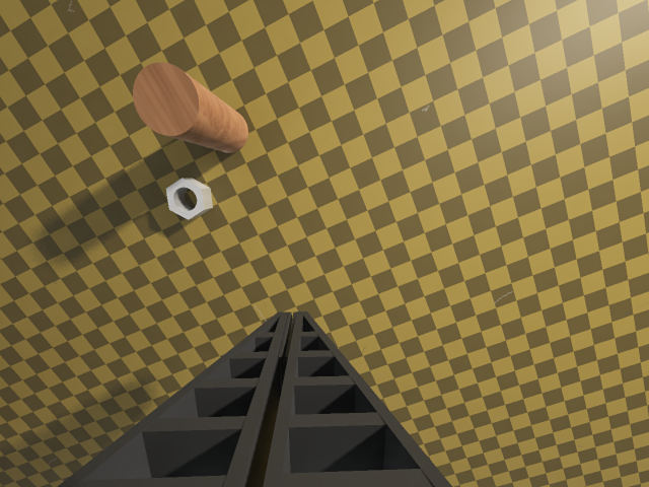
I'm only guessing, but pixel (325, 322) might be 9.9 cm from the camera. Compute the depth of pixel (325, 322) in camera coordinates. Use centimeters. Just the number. 15.8
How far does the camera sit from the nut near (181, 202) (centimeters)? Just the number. 13.5
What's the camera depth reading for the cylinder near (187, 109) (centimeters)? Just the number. 8.1
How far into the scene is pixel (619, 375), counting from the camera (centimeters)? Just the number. 16.4
